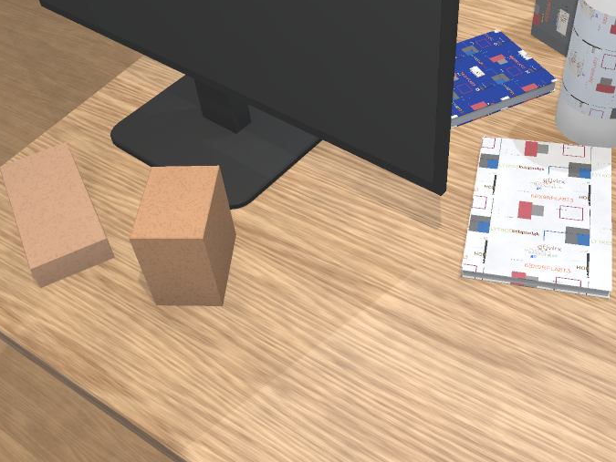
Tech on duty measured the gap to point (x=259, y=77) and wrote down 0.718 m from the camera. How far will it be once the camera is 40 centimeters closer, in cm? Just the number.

31.8

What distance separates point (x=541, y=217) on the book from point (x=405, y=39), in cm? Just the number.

25

